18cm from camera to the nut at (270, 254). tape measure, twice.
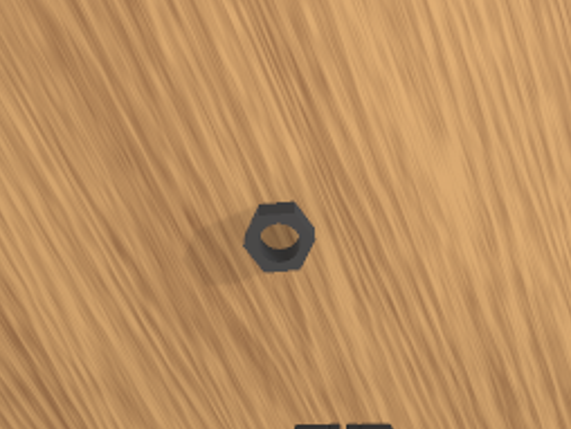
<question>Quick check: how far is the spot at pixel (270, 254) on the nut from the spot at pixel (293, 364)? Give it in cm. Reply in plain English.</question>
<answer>The spot at pixel (270, 254) on the nut and the spot at pixel (293, 364) are 3.3cm apart.</answer>
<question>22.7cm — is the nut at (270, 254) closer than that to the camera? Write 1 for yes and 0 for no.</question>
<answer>1</answer>
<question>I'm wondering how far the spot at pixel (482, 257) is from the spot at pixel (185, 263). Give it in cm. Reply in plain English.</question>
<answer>As the crow flies, the spot at pixel (185, 263) to the spot at pixel (482, 257) is 7cm.</answer>
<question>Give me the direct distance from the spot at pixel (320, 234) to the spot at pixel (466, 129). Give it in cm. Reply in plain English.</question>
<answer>Straight-line distance, the spot at pixel (320, 234) to the spot at pixel (466, 129): 4.1cm.</answer>
